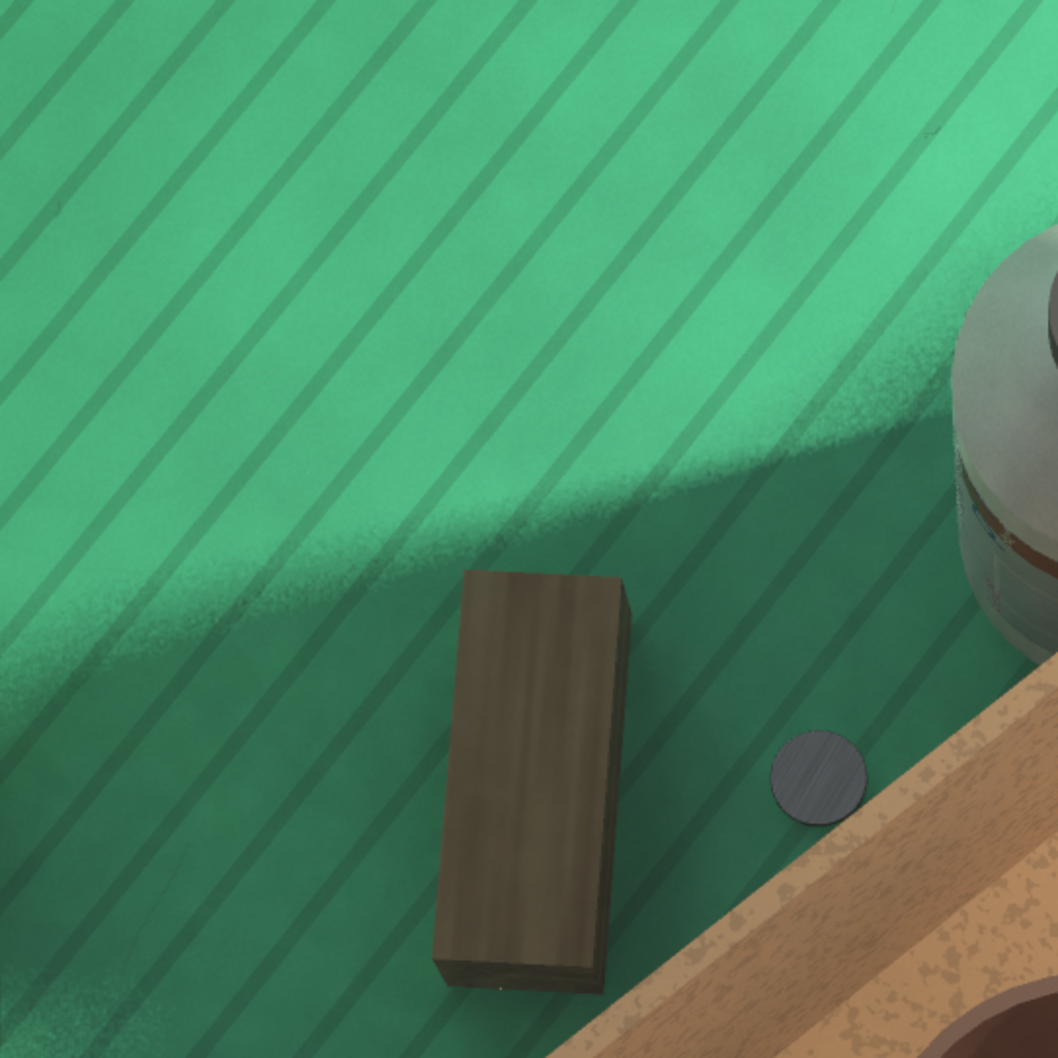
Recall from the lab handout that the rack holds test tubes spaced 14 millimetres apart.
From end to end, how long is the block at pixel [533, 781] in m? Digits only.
0.077

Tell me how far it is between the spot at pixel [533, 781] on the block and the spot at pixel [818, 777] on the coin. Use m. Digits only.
0.058

